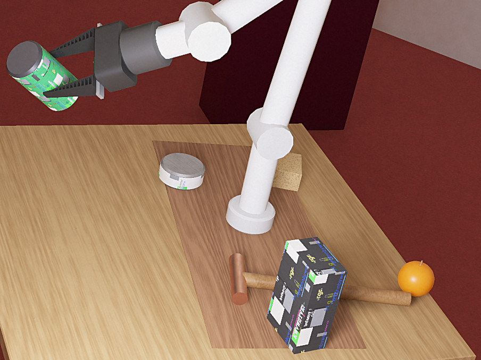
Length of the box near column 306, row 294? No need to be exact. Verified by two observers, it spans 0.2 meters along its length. 0.2 meters
